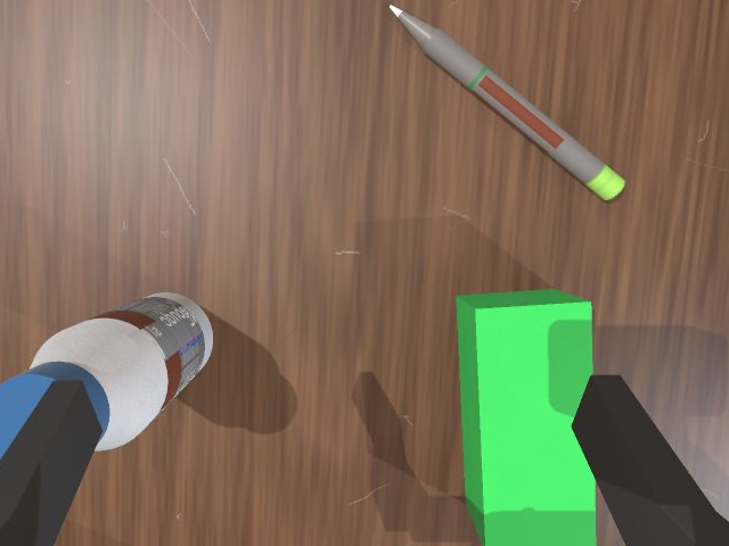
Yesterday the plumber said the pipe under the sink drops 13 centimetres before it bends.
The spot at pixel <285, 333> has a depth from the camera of 25 centimetres.
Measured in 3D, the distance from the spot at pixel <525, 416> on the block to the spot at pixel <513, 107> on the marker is 13 centimetres.
